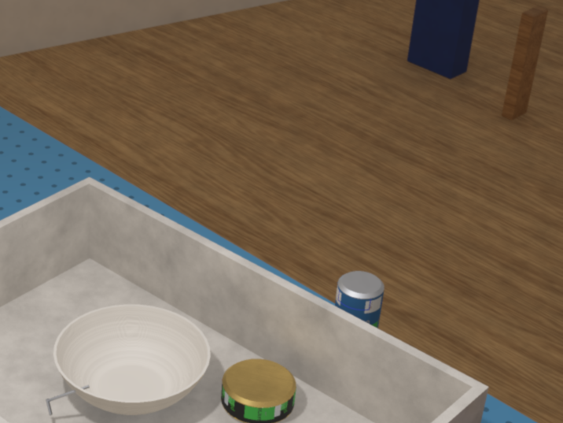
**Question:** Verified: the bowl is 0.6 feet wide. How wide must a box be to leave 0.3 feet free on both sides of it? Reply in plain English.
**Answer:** That would be 1.2 feet.

